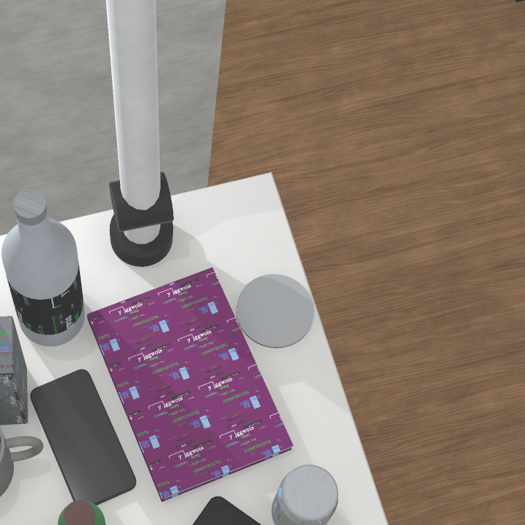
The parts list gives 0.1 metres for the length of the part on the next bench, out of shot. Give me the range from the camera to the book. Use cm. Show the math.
Actual span ≈ 15.5 cm
Edge pixels: (123, 408), (252, 356)
Apparent span = √((252 - 123)² + (408 - 356)²) = 139 px
Focal length ≈ 1280 px
Distance = focal length · actual span / apparent span = 1280 · 15.5 / 139 = 142.7 cm
